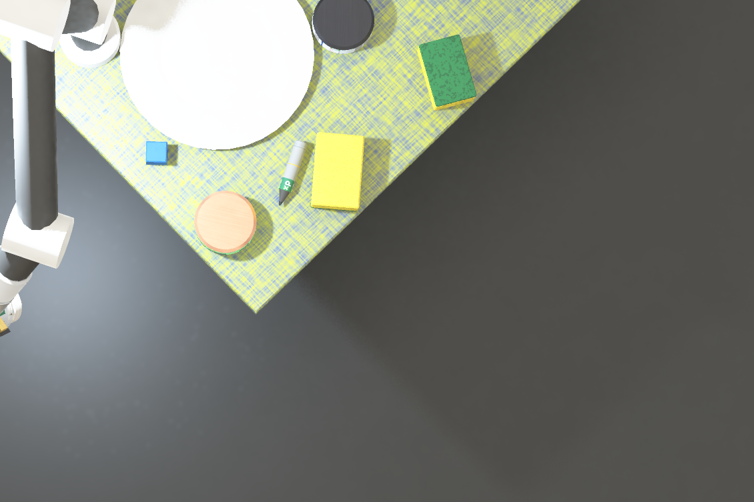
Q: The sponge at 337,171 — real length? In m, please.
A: 0.1 m
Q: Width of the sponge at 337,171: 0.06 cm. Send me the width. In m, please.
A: It looks closer to 0.06 m, so I'd double-check that 0.06 cm.
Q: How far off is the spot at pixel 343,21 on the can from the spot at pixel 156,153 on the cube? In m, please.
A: 0.31 m
